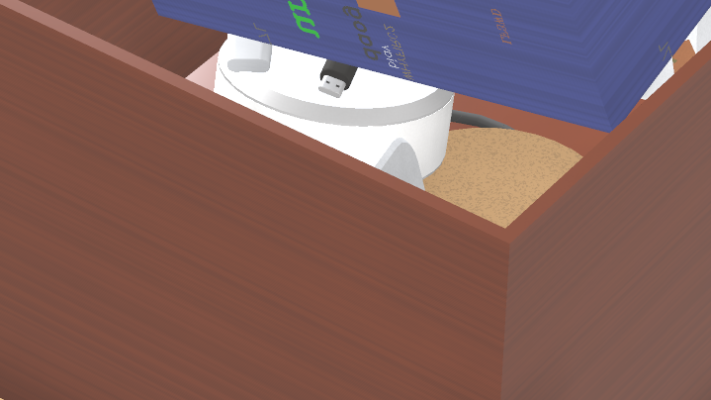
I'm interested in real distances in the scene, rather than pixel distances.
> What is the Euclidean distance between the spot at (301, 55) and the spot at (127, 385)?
6.5 in
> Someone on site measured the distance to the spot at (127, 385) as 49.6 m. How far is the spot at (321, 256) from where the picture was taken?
45.9 in
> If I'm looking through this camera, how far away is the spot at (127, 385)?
It looks closer to 49.6 in, so I'd double-check that 49.6 m.
